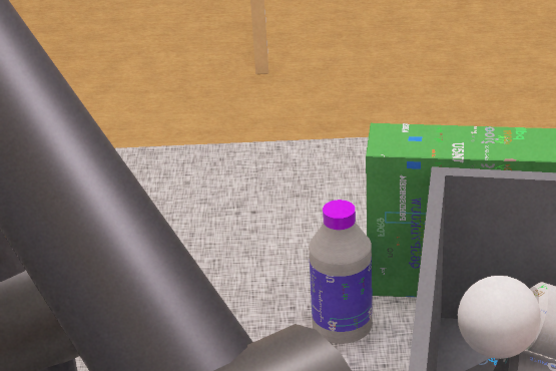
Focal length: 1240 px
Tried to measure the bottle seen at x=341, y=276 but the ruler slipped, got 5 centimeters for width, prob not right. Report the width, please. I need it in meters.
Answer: 0.057 m
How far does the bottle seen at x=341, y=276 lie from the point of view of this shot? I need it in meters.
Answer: 1.139 m
